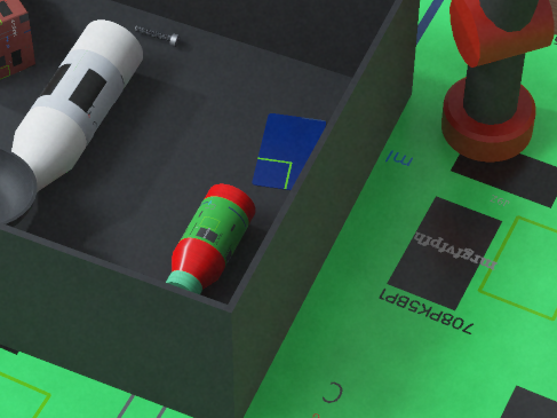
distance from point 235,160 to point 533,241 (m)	0.28
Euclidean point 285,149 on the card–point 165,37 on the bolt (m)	0.17
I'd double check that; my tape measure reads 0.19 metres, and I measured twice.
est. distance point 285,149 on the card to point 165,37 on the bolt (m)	0.19
